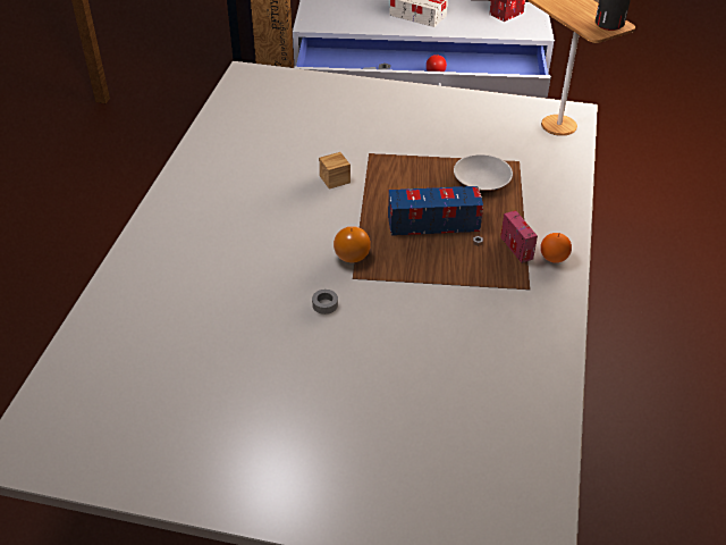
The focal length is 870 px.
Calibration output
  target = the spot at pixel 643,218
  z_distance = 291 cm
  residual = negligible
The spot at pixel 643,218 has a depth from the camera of 291 cm.
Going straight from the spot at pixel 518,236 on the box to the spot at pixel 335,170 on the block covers 46 cm.
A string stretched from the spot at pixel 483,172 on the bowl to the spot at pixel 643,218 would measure 106 cm.
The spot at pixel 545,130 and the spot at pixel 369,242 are 66 cm apart.
